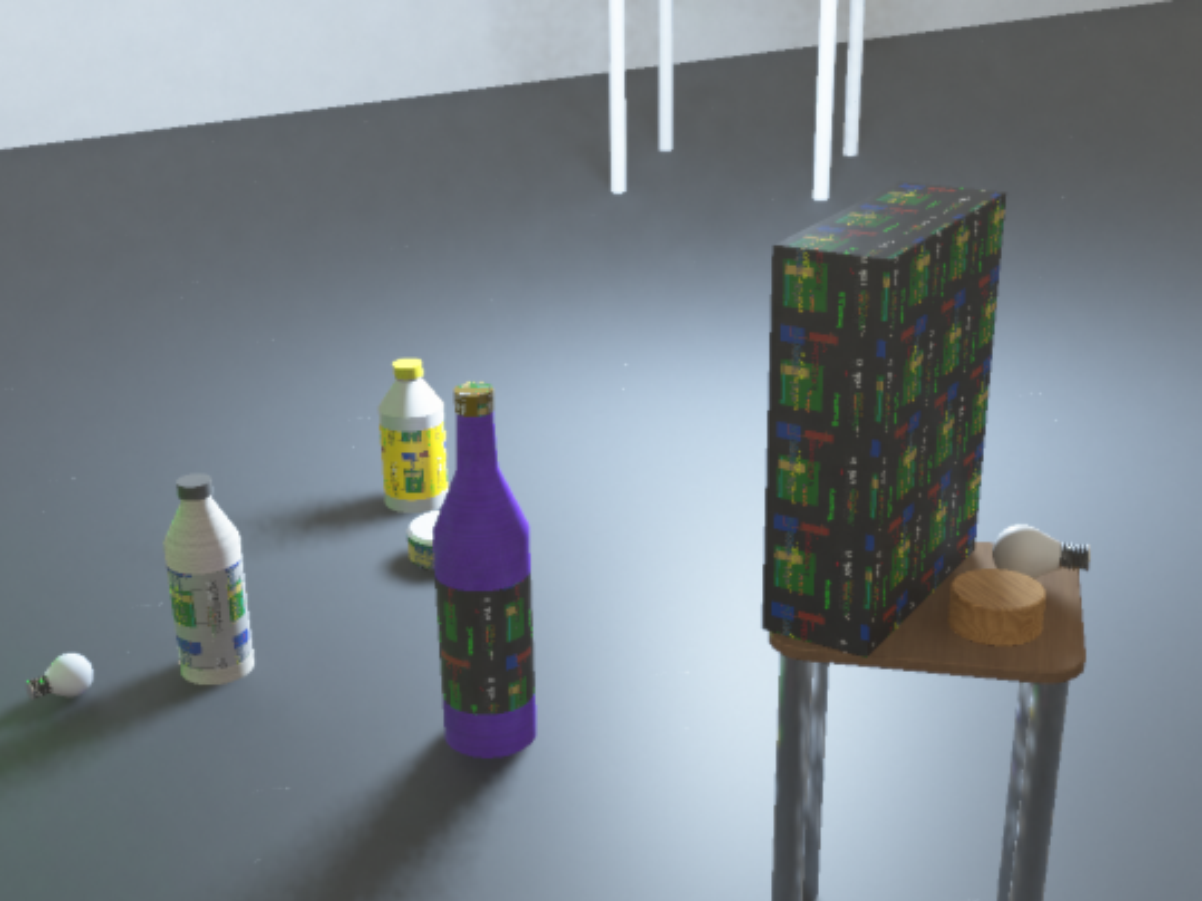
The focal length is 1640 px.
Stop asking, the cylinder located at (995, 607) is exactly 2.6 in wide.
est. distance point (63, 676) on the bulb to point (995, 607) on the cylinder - 45.6 in
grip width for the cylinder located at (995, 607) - 2.6 in
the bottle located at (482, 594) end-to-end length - 16.7 in
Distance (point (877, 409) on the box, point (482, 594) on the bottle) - 26.4 in
